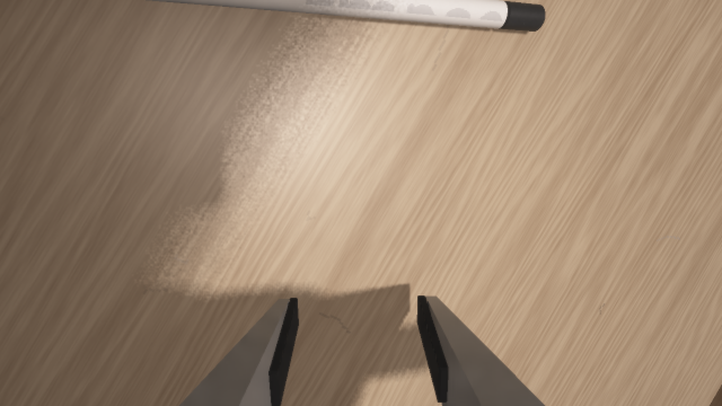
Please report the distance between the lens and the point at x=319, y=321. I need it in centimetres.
It's 13.2 cm away.
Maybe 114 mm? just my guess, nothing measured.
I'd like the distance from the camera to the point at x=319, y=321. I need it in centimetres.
13.2 cm from the camera.
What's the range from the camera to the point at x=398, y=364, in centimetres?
It's about 14.4 cm away.
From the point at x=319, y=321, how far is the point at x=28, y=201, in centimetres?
Estimated: 8 cm.
